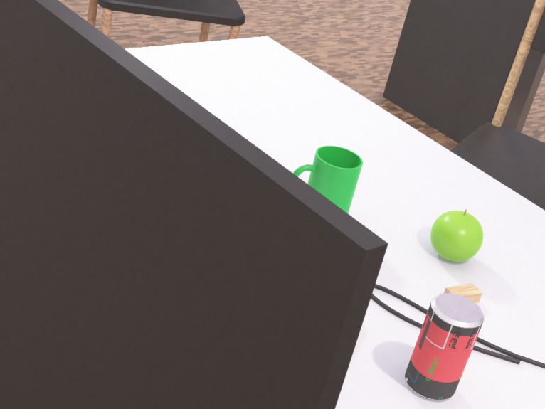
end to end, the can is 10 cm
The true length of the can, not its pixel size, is 10 cm.
